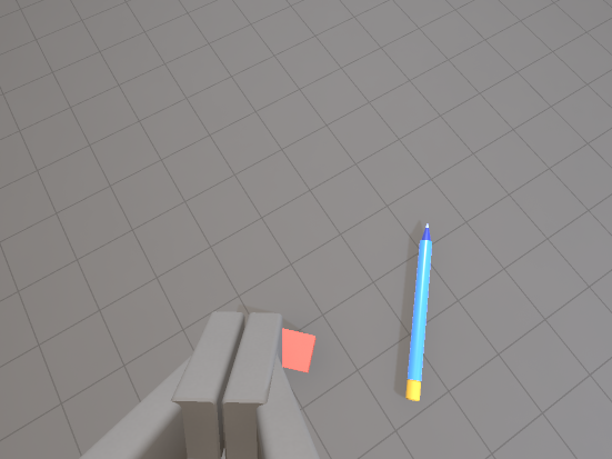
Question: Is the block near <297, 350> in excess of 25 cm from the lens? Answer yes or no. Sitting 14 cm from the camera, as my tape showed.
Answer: no

